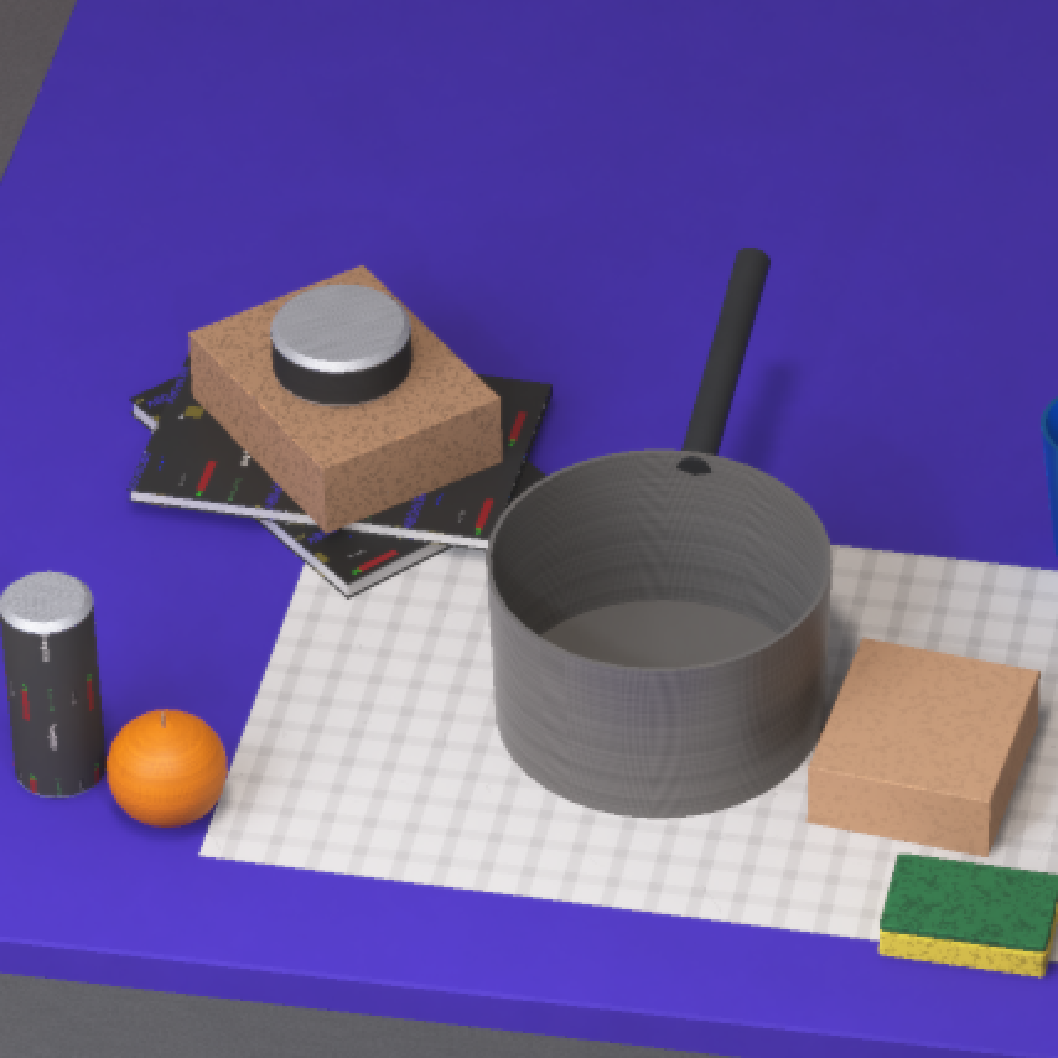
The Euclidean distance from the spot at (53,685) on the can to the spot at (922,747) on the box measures 0.5 metres.
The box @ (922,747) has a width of 0.11 metres.
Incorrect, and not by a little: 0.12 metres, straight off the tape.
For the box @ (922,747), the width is 0.12 metres.
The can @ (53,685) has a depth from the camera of 3.7 metres.
